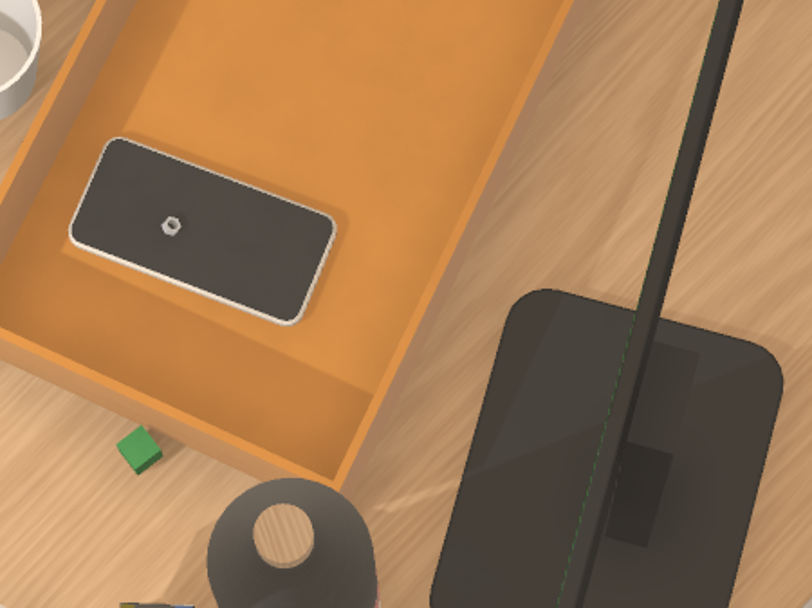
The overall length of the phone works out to 0.15 meters.
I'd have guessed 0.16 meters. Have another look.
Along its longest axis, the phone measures 0.15 meters.
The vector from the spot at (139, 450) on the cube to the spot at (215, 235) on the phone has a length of 0.14 meters.
